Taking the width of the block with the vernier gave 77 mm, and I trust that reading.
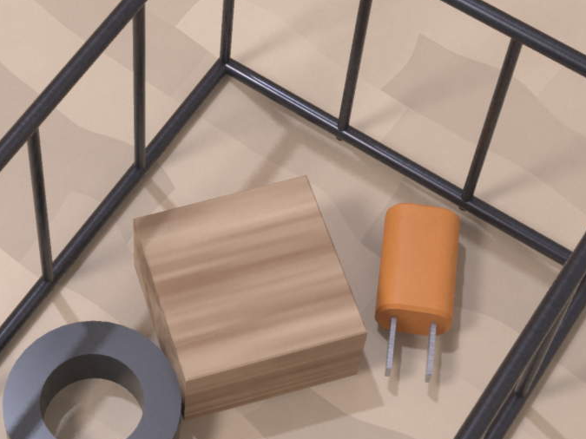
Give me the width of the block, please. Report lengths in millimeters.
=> The answer is 77 mm.
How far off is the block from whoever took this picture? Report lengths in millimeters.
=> It's 660 mm away.
